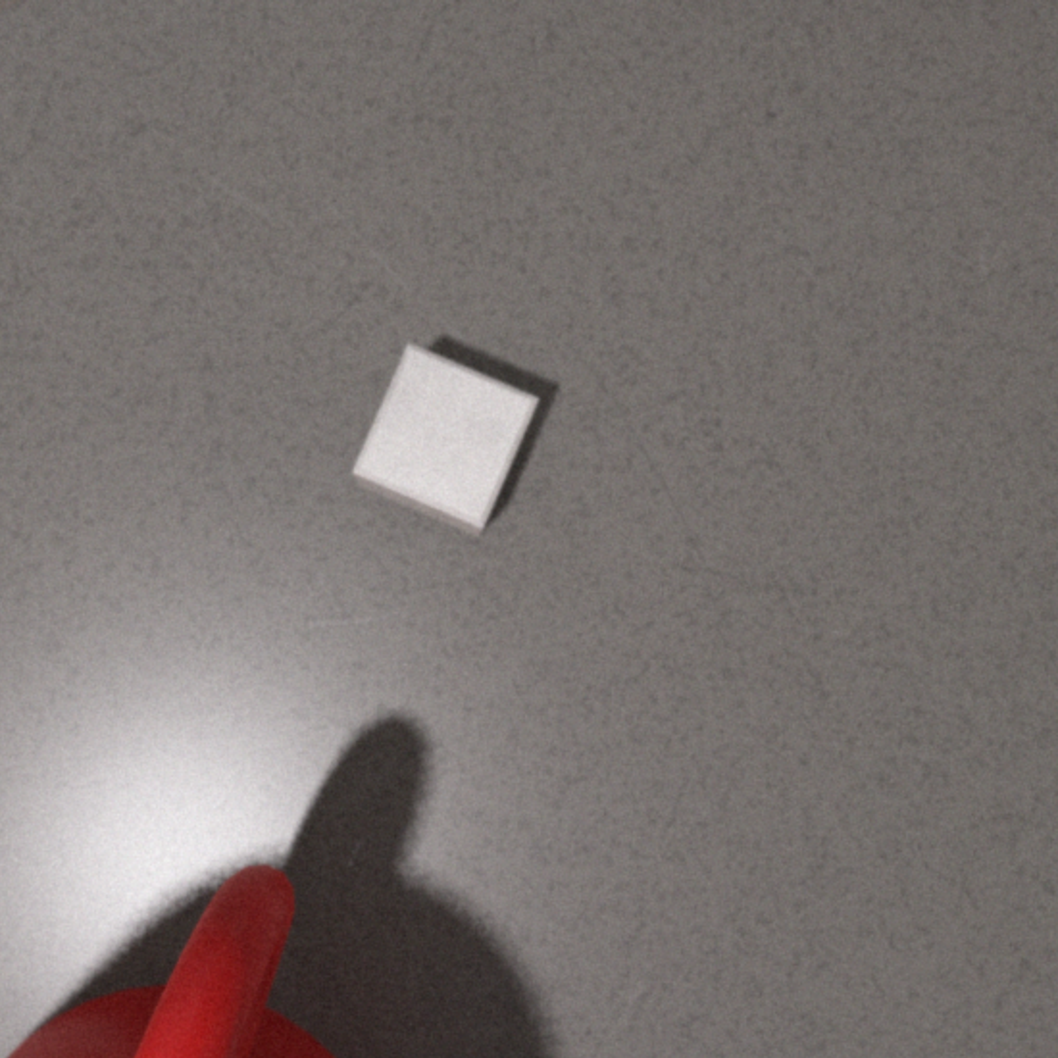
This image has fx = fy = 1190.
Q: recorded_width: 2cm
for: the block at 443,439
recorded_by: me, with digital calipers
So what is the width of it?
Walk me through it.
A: True span ≈ 2.0 cm, as given
There's nothing to calculate: the width is 2.0 cm.
